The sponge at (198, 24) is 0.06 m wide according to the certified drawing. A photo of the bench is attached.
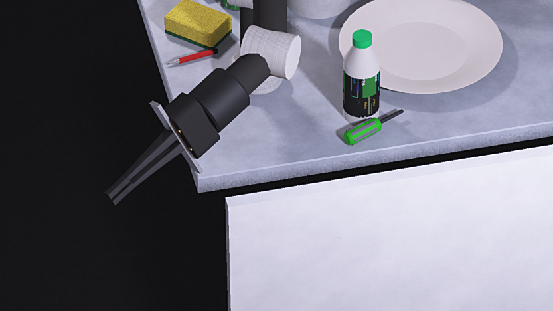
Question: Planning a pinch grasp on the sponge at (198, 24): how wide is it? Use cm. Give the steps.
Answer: Real size ≈ 6.0 cm (given)
So the width is 6.0 cm.
